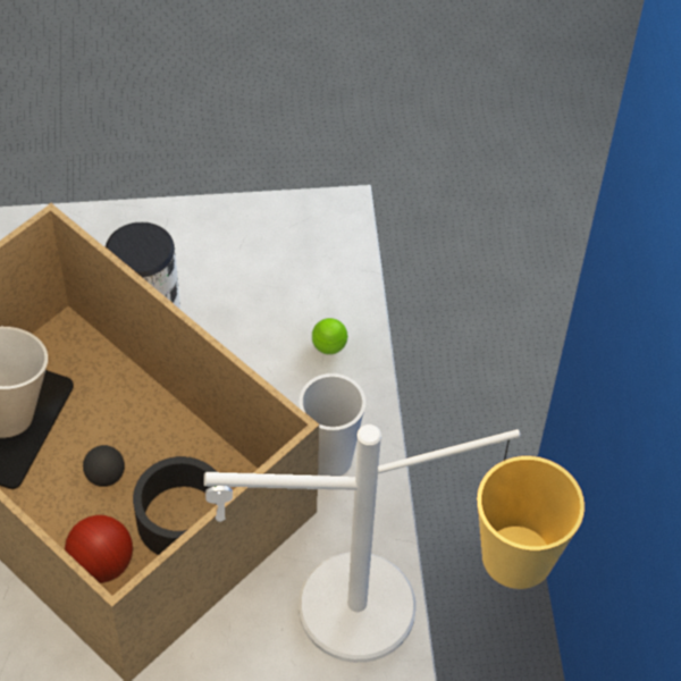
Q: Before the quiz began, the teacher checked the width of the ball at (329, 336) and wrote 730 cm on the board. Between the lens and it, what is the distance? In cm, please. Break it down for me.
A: 730 cm can't be right, so I'll go by the picture.
Real size ~ 3.9 cm
Endpoints: (316, 323), (342, 348)
Size in pixels = sqrt((342 - 316)**2 + (348 - 323)**2) = 36 px
Focal length ~ 1690 px
Depth = focal length * real size / size in pixels = 1690 * 3.9 / 36 = 183.1 cm
